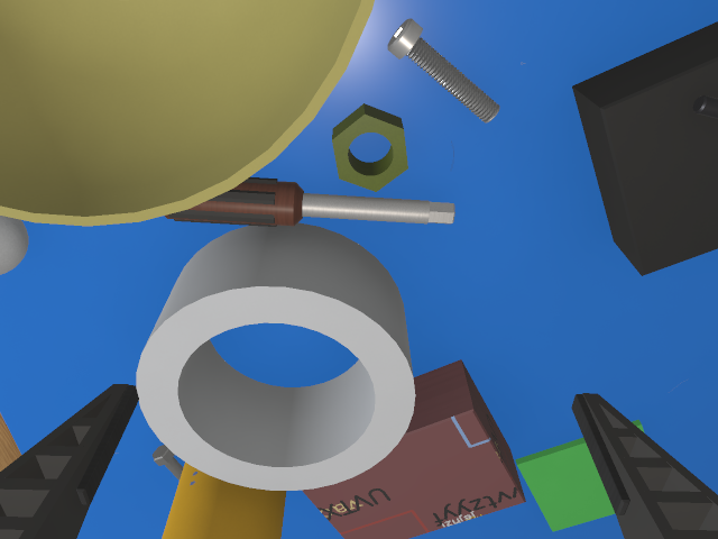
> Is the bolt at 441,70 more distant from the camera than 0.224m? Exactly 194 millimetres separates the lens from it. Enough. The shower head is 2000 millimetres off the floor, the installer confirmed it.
no
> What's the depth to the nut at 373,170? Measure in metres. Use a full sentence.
The nut at 373,170 has a depth from the camera of 0.214m.
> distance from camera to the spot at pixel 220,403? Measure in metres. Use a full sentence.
The spot at pixel 220,403 has a depth from the camera of 0.253m.
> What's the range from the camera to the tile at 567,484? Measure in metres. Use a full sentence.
The camera is separated from the tile at 567,484 by 0.317m.
